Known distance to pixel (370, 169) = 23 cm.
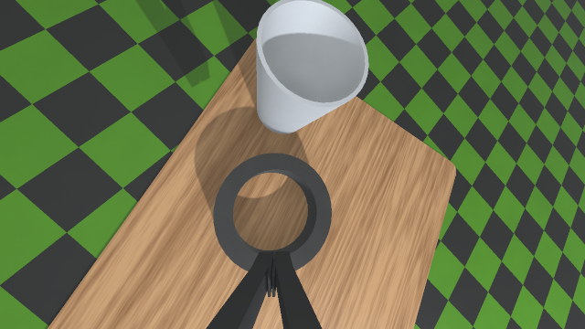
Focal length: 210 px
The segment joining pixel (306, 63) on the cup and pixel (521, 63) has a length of 40.1 cm.
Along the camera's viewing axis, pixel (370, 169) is 23 cm out.
